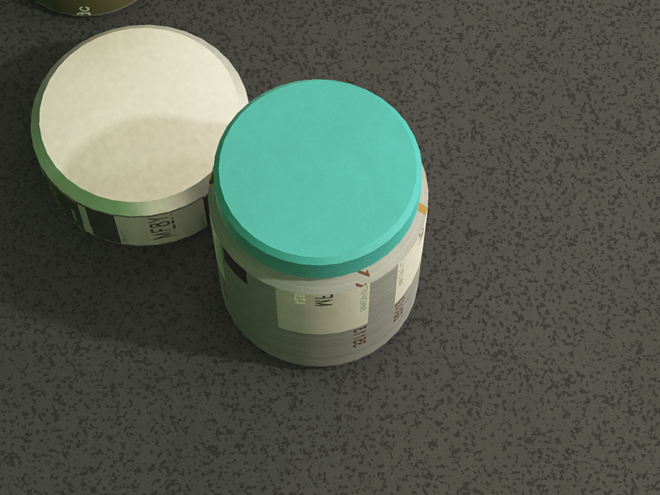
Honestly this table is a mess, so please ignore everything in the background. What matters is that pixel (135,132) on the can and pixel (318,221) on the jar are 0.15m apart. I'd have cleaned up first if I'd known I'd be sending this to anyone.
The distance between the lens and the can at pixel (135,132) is 0.8m.
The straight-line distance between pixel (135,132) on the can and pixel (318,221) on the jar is 0.15m.
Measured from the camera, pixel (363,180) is 0.7m away.
